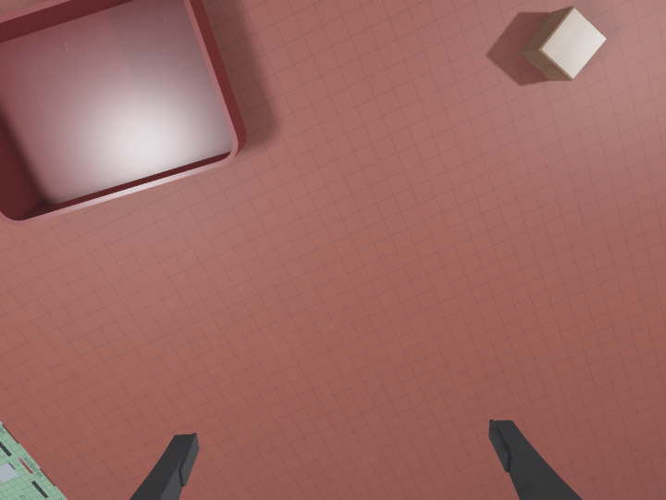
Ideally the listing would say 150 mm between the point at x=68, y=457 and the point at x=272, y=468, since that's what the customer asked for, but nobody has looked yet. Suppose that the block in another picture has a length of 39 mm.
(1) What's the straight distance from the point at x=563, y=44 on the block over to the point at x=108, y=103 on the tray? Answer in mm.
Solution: around 320 mm
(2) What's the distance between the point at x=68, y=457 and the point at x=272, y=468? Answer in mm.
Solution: around 190 mm
